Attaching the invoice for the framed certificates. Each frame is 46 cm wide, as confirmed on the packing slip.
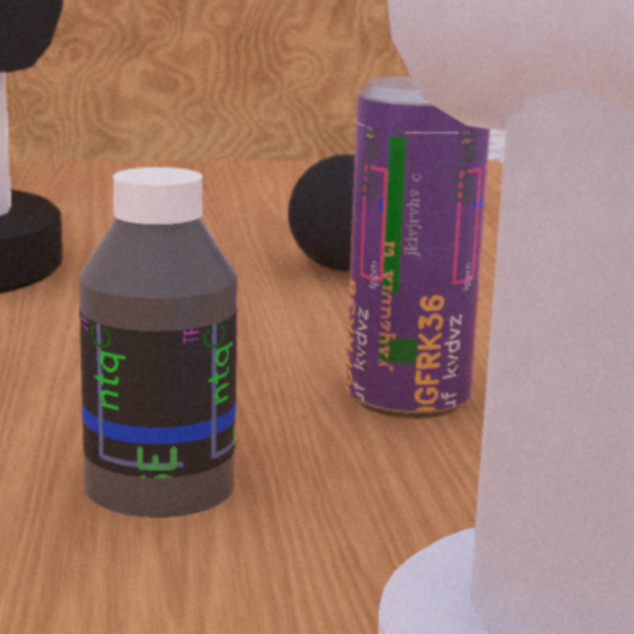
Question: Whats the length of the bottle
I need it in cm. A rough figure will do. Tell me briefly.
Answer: The span of the bottle along its longest direction is 12 cm.

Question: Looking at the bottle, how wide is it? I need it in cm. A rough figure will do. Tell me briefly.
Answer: The true width of the bottle is 5 cm.

